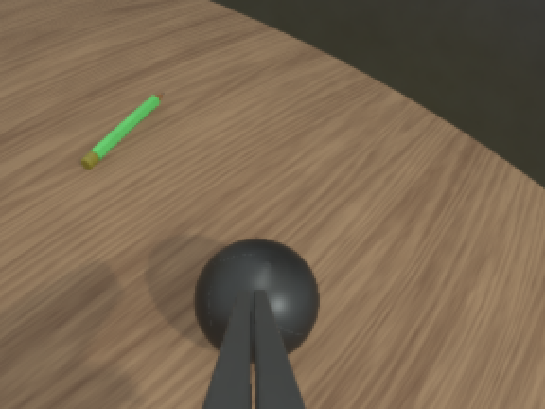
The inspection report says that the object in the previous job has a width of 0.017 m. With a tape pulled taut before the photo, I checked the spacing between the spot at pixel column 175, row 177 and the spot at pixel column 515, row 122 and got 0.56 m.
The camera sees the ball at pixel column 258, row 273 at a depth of 0.187 m.
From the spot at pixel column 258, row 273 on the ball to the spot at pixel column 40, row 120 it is 0.264 m.
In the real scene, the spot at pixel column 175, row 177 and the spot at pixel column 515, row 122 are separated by 0.56 m, point to point.
